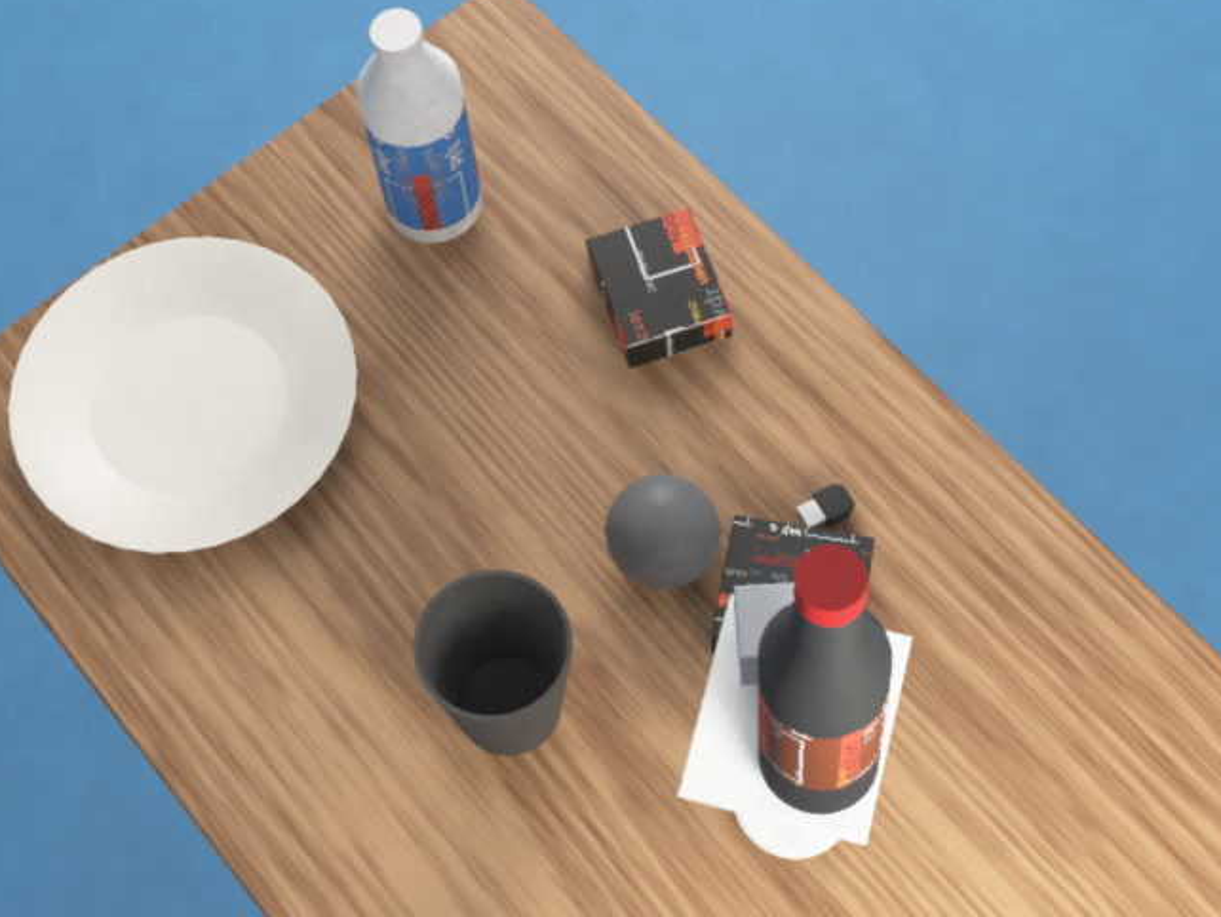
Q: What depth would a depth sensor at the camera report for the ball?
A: ~1332 mm.
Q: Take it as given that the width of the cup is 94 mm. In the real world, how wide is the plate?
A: ~215 mm.
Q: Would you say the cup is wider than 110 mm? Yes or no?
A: No.
